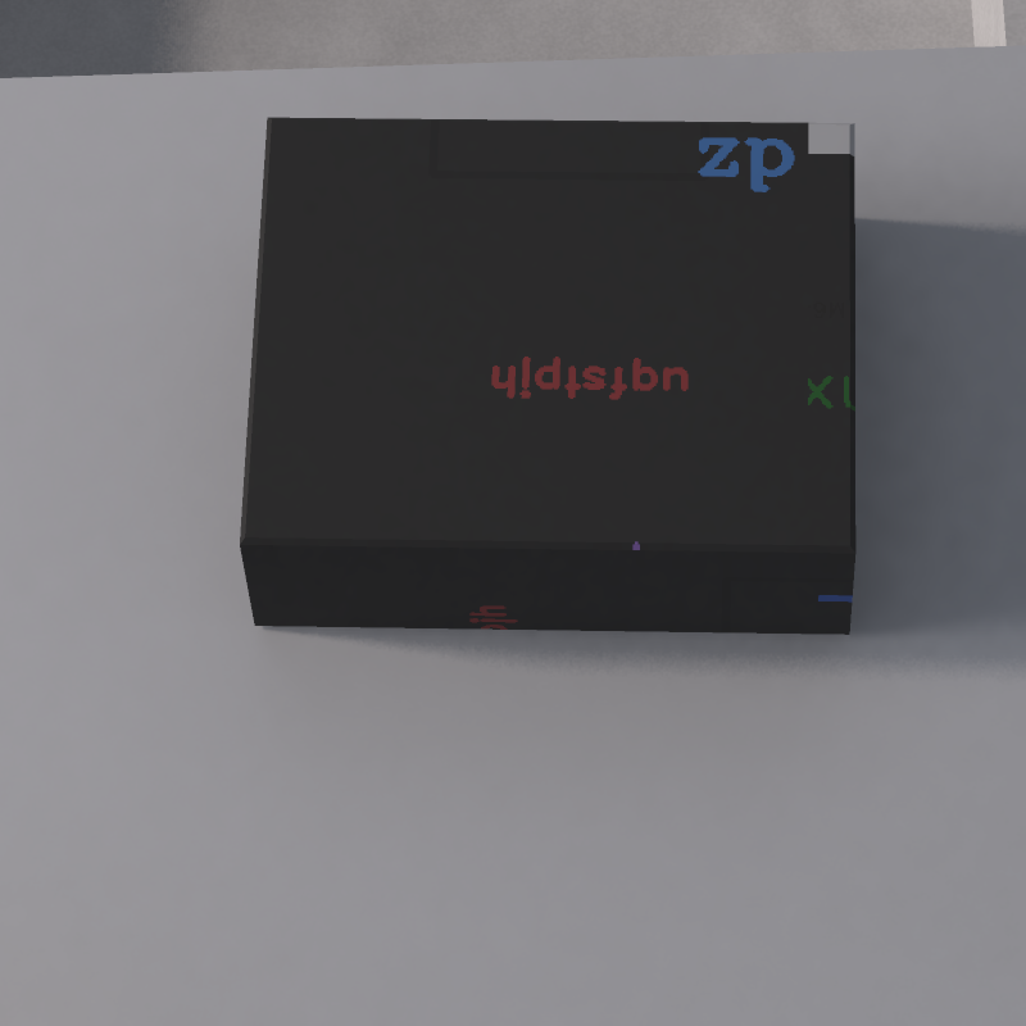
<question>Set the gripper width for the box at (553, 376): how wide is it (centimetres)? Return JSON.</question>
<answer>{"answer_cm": 8.8}</answer>
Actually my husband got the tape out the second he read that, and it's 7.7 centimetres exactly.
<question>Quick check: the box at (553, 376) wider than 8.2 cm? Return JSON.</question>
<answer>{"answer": false}</answer>
